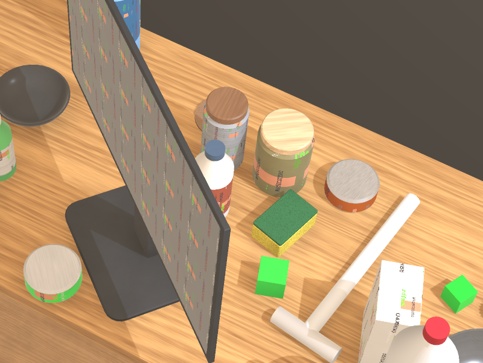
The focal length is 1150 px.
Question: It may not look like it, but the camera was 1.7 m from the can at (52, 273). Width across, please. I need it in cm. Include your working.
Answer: Depth = 170.0 cm (your figure)
Endpoints: (23, 273), (81, 273)
Span in the image = 81 - 23 = 58 px
Real span = depth * span in the image / focal length = 170.0 * 58 / 1150 = 8.6 cm
